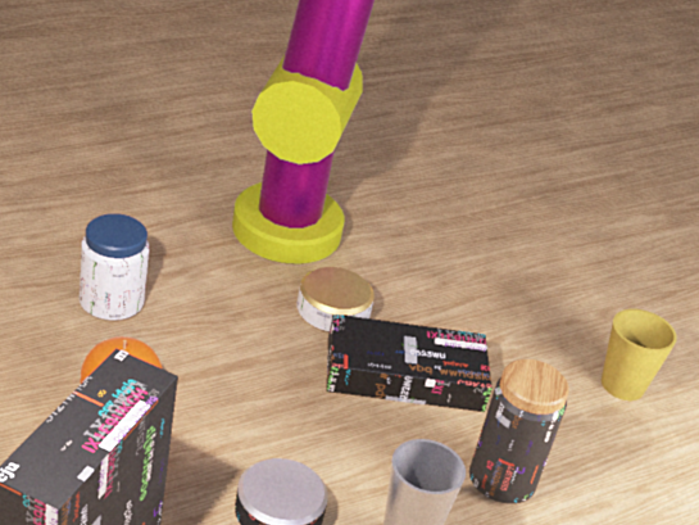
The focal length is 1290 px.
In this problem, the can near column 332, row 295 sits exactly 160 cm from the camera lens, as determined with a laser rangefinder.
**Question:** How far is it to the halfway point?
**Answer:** 80 cm

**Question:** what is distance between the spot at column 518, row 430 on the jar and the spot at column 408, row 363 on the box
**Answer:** 20.7 cm

